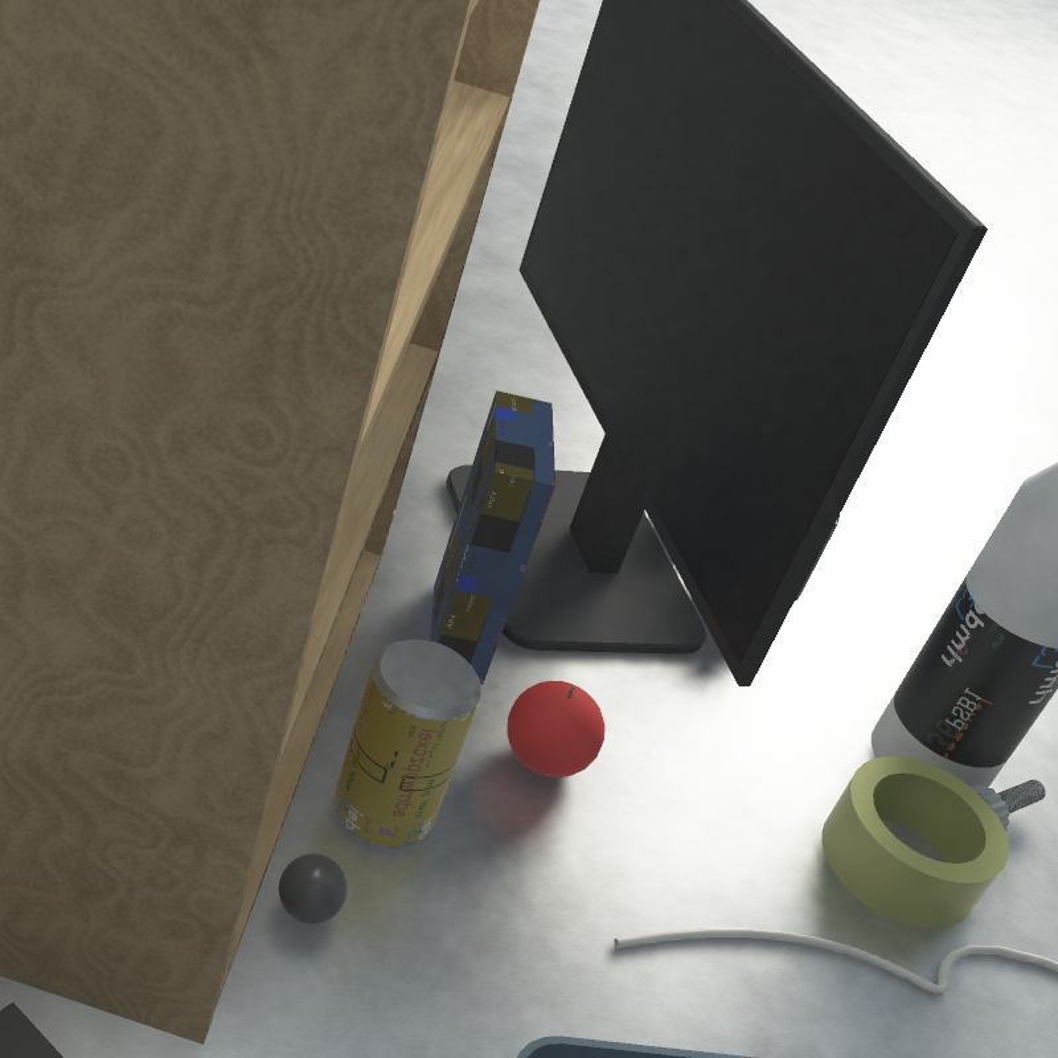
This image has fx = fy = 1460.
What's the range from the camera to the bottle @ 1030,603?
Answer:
Close to 94.1cm.
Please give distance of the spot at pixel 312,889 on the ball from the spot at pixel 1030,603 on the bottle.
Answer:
Approximately 49.8cm.
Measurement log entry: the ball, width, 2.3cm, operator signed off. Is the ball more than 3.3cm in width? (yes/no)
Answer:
no
